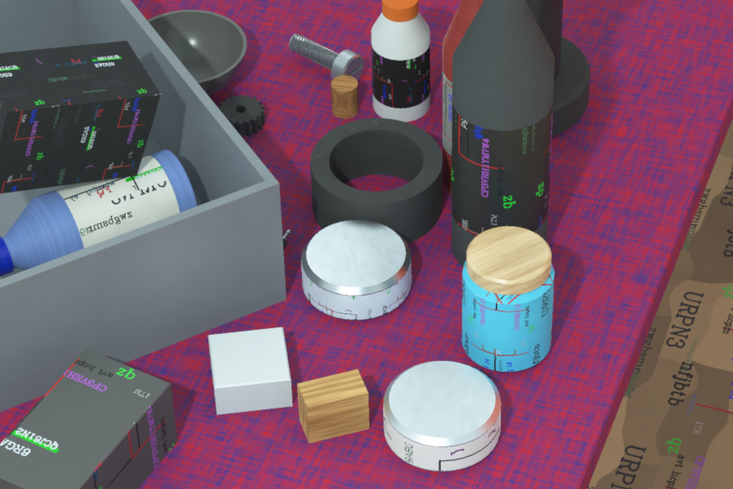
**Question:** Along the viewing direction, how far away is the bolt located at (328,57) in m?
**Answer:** 1.99

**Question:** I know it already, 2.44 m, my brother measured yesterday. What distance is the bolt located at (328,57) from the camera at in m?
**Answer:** 2.44

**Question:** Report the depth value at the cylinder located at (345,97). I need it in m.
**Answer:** 2.38

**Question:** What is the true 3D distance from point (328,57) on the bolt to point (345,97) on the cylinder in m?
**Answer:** 0.07

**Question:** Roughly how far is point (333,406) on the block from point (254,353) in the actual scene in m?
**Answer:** 0.1

